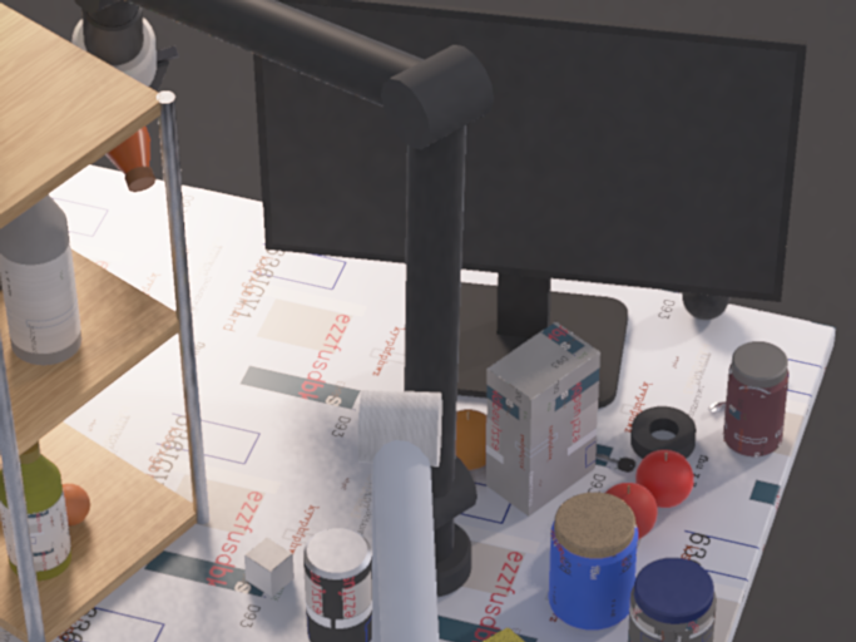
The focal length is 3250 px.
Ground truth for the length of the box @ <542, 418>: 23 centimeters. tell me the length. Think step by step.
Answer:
Physical span = 23.0 cm (from the question)
So the length is 23.0 cm.
